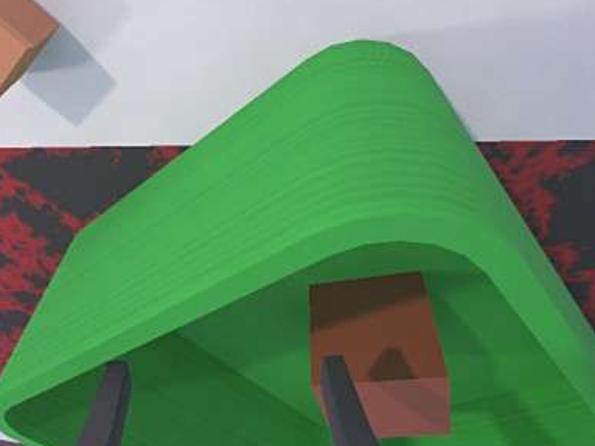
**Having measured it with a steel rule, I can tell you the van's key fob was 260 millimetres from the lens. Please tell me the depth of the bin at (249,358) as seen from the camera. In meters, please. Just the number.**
0.285

